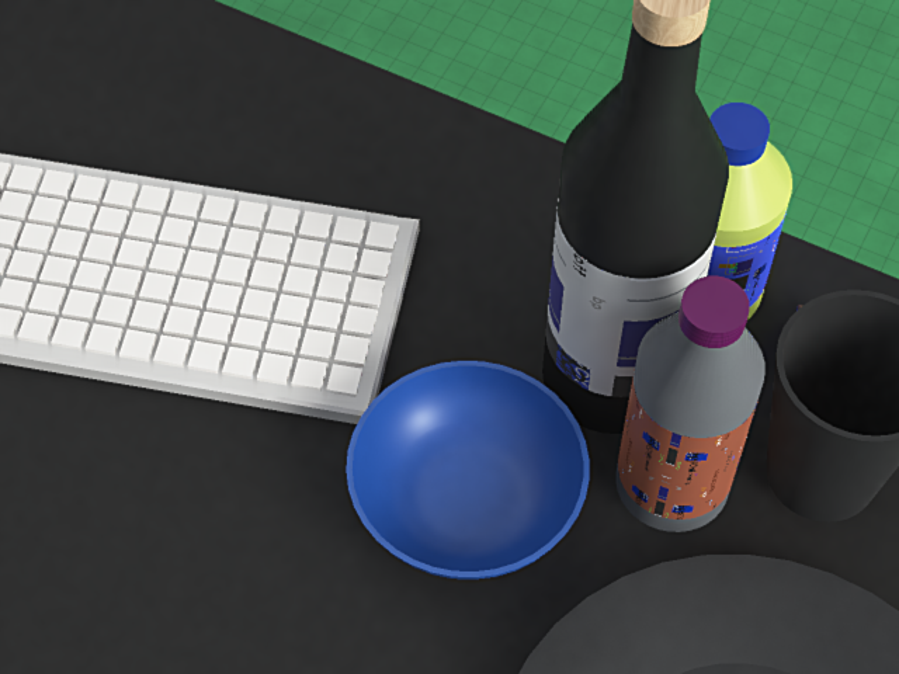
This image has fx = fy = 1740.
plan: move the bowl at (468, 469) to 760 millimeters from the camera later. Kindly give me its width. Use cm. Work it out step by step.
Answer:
Depth ≈ 87.9 cm
Endpoints: (347, 470), (587, 470)
Size in pixels = 587 - 347 = 240 px
True size = depth · size in pixels / focal length = 87.9 · 240 / 1740 = 12.1 cm
